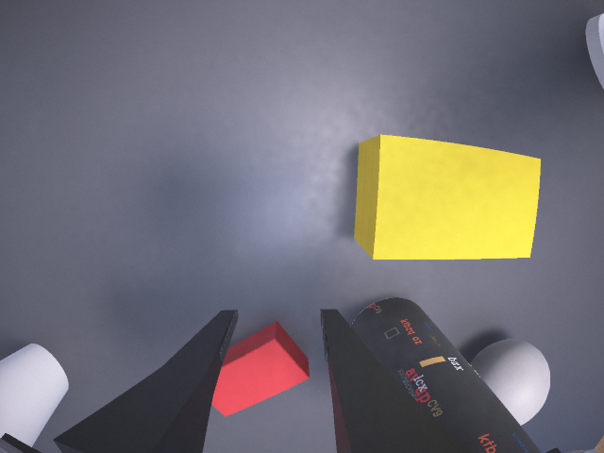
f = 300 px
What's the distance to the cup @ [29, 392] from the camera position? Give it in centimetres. 13.6cm from the camera.
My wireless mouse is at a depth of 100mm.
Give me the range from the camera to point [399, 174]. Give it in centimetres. Maybe 12.1cm.
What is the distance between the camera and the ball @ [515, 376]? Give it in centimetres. 13.6cm or so.
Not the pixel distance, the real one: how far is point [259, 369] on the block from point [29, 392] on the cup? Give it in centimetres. I'd say 18.7cm.
